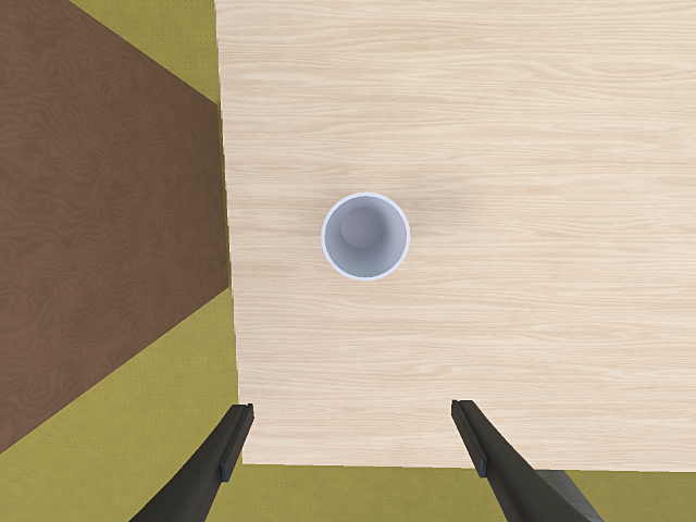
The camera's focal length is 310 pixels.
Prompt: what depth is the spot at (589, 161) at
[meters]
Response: 0.342

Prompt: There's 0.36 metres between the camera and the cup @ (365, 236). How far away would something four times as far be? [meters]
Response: 1.44

